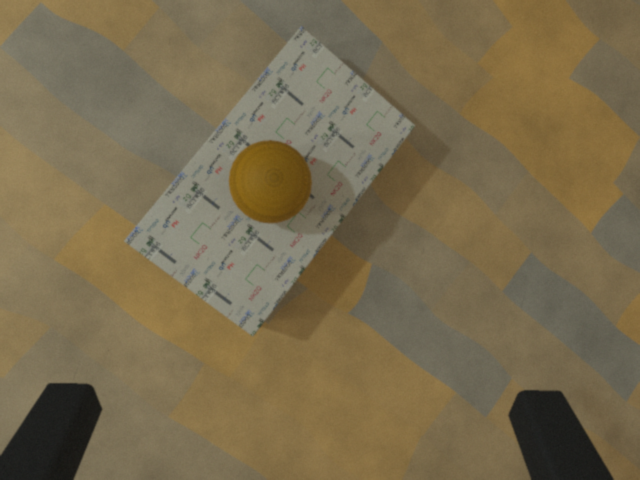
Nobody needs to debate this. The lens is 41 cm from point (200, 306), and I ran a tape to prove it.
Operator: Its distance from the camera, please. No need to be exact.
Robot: 41 cm.
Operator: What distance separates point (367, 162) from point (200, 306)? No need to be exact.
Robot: 18 cm.
